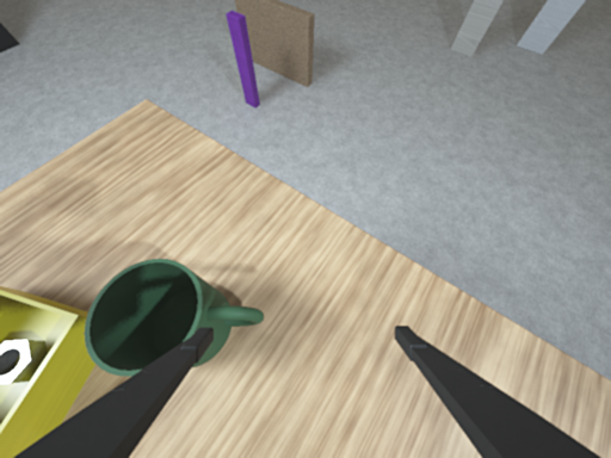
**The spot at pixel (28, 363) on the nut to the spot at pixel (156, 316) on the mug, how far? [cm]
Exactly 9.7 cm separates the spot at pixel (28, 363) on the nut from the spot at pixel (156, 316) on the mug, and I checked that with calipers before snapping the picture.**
Measured in 3D, the distance from the spot at pixel (28, 363) on the nut to the spot at pixel (156, 316) on the mug is 9.7 cm.

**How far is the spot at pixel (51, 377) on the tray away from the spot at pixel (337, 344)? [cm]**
The straight-line distance between the spot at pixel (51, 377) on the tray and the spot at pixel (337, 344) is 22.4 cm.

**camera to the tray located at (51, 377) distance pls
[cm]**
The range from the camera to the tray located at (51, 377) is 18.4 cm.

